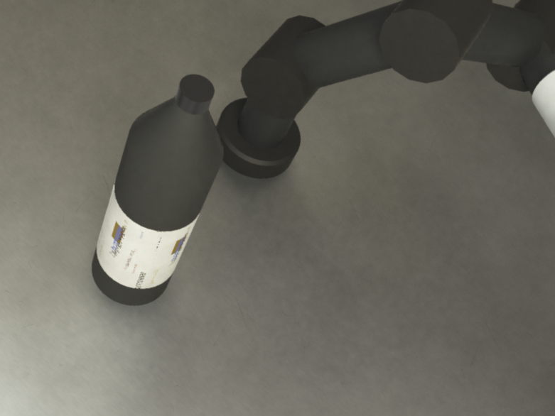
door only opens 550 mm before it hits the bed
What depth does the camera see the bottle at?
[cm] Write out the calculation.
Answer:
Physical size ≈ 8.4 cm
Edges: (116, 176), (204, 202)
Size in pixels = √((204 − 116)² + (202 − 176)²) = 92 px
Focal length ≈ 920 px
Depth = focal length × physical size ÷ size in pixels = 920 × 8.4 ÷ 92 = 84.0 cm
